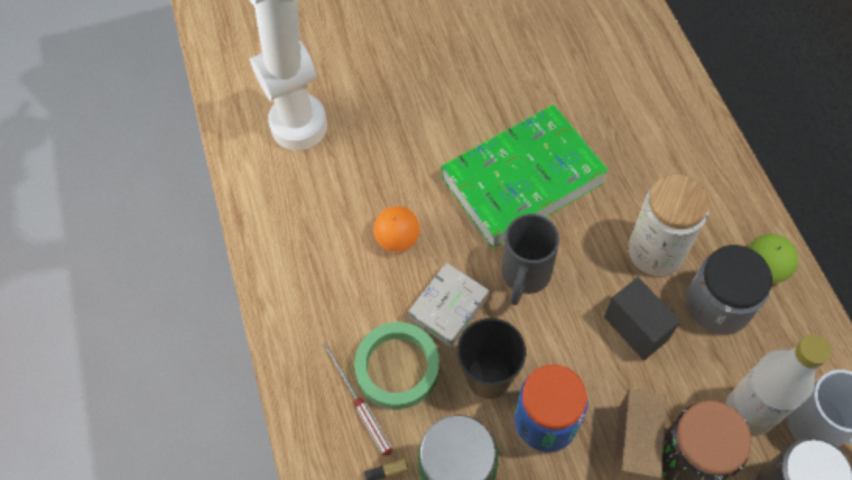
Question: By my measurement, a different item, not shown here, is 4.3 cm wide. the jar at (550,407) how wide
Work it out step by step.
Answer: Distance ≈ 100.6 cm
Opposite edges: (517, 408), (586, 408)
Apparent span = 586 - 517 = 69 px
Focal length ≈ 910 px
Physical span = distance * apparent span / focal length = 100.6 * 69 / 910 = 7.6 cm
